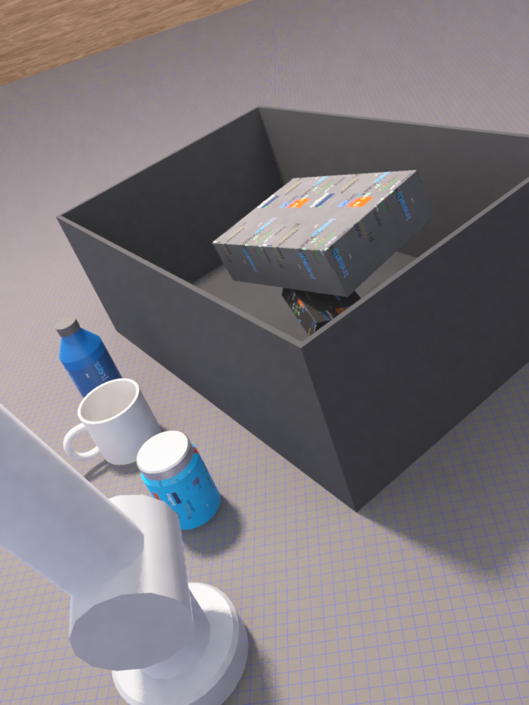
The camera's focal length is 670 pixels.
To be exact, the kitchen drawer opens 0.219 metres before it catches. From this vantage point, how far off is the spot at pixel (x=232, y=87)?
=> 2.166 metres.
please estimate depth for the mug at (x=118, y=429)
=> 0.828 metres.
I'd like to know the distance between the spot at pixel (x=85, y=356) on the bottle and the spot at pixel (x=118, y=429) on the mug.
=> 0.13 metres.
